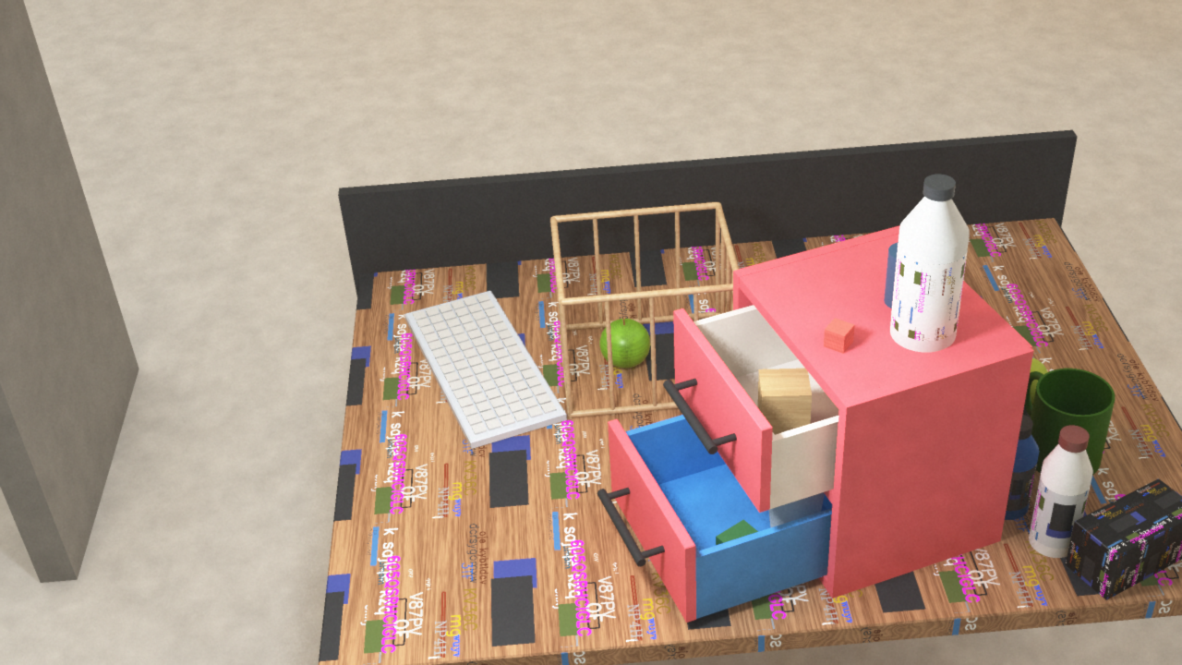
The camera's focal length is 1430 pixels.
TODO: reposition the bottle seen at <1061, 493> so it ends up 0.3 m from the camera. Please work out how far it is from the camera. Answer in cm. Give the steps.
Actual size ~ 5.1 cm
Edges: (1039, 486), (1087, 496)
Size in the image = sqrt((1087 - 1039)**2 + (496 - 486)**2) = 49 px
Depth = focal length * actual size / size in the image = 1430 * 5.1 / 49 = 148.8 cm
